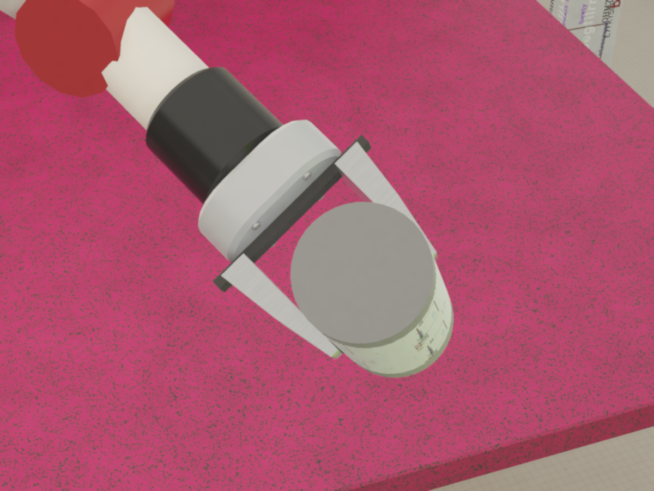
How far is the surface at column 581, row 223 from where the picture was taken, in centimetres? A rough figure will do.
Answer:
I'd estimate 121cm.
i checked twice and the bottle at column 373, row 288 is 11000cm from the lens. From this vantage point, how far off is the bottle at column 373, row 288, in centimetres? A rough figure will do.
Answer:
That 11000cm doesn't fit this picture. I'd estimate 54cm.
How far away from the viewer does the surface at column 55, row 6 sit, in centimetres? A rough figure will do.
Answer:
Its depth is about 65cm.
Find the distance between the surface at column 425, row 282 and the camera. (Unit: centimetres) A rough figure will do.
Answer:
About 54cm.
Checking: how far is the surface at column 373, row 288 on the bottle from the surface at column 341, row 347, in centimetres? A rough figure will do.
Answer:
Estimated: 4cm.
